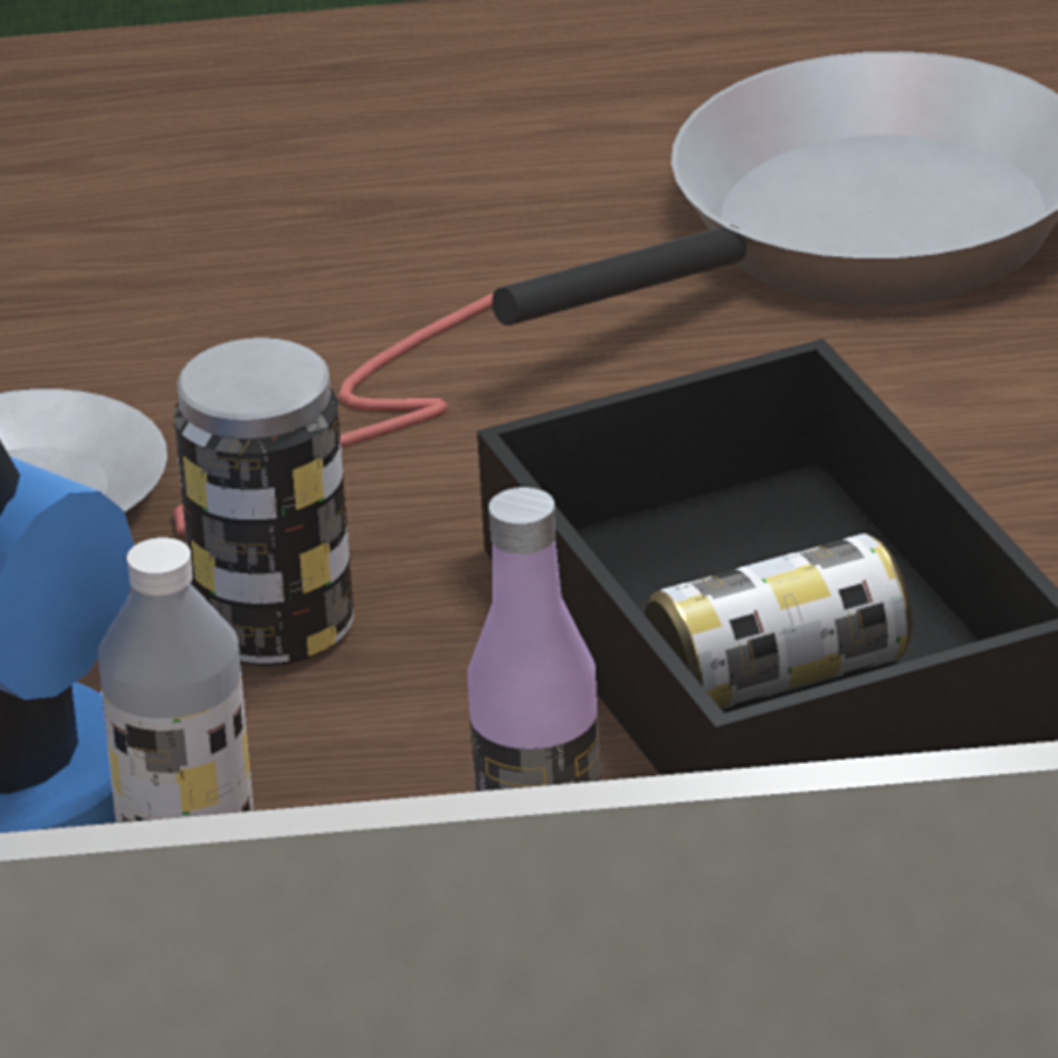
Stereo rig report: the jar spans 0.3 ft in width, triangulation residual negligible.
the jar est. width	0.3 ft
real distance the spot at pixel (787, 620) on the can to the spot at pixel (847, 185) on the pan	1.9 ft
